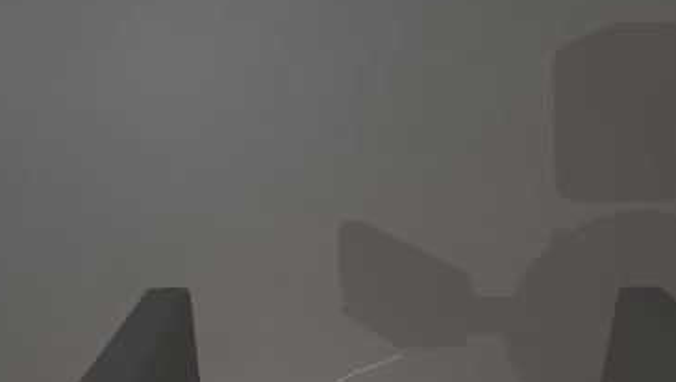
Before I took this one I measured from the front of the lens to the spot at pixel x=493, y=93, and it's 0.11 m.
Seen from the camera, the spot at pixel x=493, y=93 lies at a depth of 0.11 m.
